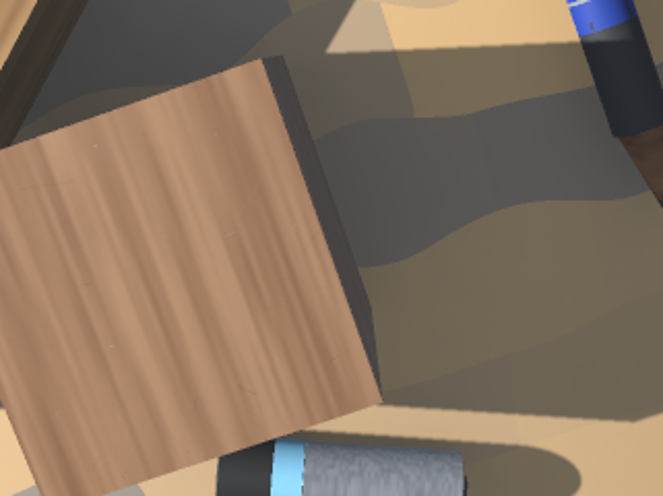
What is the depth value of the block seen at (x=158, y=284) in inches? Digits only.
5.7
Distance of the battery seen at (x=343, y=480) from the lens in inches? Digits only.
7.7
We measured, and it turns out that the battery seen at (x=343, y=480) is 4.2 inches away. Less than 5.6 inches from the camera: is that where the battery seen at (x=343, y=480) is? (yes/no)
Yes
